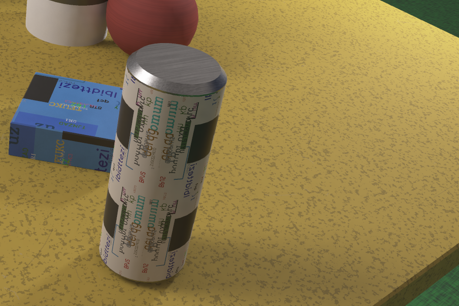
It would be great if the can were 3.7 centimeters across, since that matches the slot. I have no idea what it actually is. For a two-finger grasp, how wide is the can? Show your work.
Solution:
Distance from the camera ≈ 41.1 cm
Opposite edges: (113, 152), (204, 173)
Span in pixels = sqrt((204 - 113)^2 + (173 - 152)^2) = 93 px
Focal length ≈ 760 px
Physical span = distance from the camera * span in pixels / focal length = 41.1 * 93 / 760 = 5.0 cm
